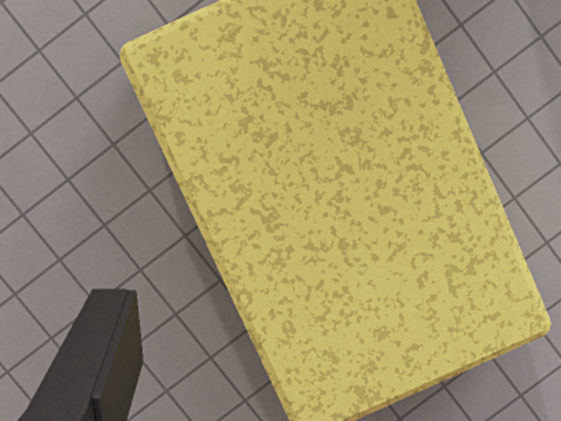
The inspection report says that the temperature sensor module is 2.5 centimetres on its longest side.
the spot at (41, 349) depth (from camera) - 20 centimetres.
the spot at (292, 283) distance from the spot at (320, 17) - 5.7 centimetres.
